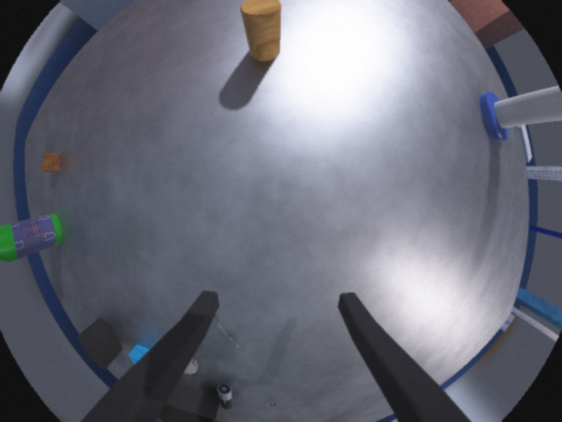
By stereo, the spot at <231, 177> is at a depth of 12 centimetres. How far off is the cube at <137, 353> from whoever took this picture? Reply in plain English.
The depth is 12.8 centimetres.
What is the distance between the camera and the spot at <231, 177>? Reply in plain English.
Based on your figure, 12 centimetres.
